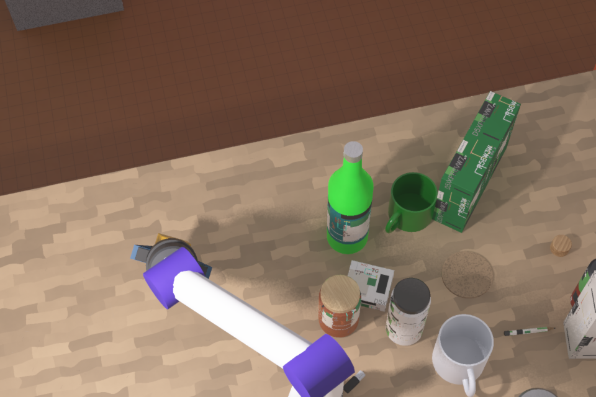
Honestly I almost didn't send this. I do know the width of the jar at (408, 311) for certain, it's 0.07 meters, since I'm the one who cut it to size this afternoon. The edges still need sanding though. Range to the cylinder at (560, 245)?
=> Approximately 1.98 meters.
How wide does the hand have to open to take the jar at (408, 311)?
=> 0.07 meters.
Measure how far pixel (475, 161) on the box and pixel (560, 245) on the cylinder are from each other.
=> Approximately 0.26 meters.
